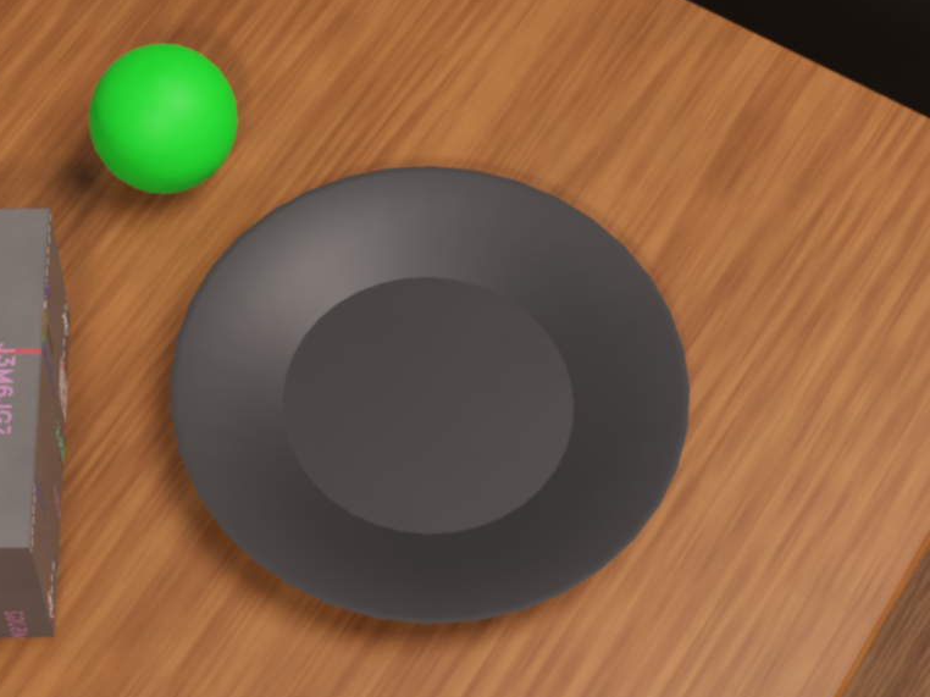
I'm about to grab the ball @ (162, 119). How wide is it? 56 millimetres
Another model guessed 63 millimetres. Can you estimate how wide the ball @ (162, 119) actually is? 56 millimetres
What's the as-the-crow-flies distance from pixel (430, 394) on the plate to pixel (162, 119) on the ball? 142 millimetres
